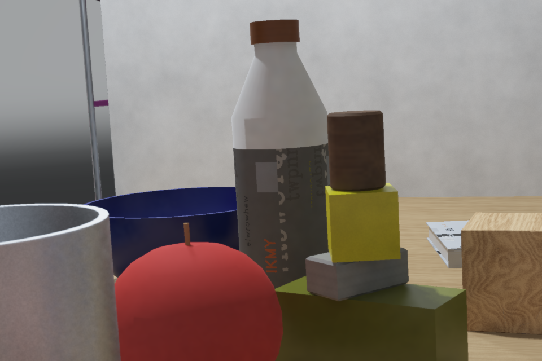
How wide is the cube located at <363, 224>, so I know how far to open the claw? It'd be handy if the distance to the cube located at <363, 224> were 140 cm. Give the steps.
Distance from the camera ≈ 41.8 cm
Endpoints: (327, 224), (398, 220)
Size in pixels = √((398 − 327)² + (224 − 220)²) = 71 px
Focal length ≈ 850 px
True size = distance from the camera × size in pixels / focal length = 41.8 × 71 / 850 = 3.5 cm
